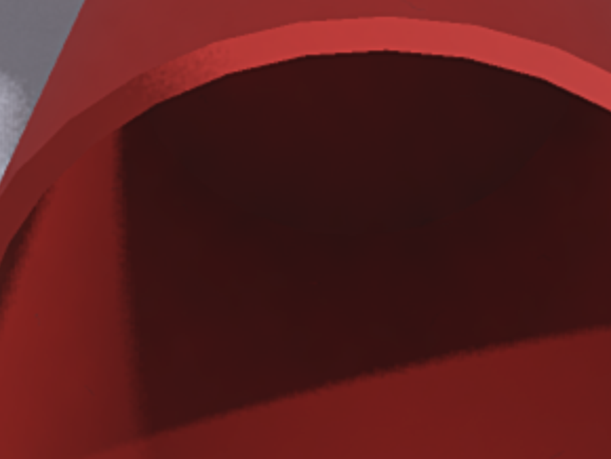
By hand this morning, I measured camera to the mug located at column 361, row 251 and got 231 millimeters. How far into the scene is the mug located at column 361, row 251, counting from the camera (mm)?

231 millimeters.

